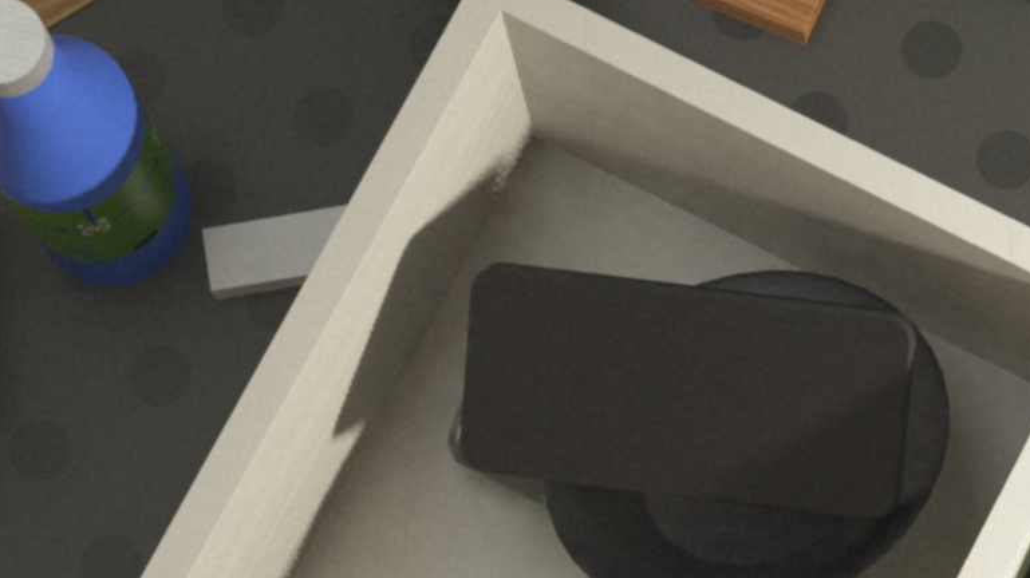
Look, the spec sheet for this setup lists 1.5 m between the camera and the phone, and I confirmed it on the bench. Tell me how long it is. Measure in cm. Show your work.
Depth = 150.0 cm (your figure)
Opposite edges: (465, 364), (907, 418)
Size in pixels = √((907 − 465)² + (418 − 364)²) = 445 px
Focal length ≈ 4250 px
Physical size = depth × size in pixels ÷ focal length = 150.0 × 445 ÷ 4250 = 15.7 cm
